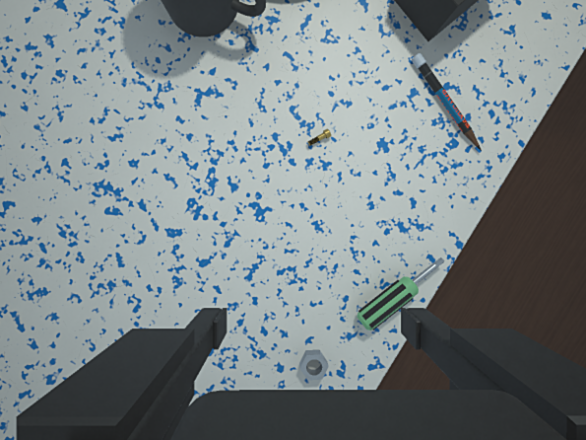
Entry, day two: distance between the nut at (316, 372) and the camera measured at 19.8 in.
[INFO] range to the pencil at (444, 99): 19.7 in
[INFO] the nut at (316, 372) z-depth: 19.8 in
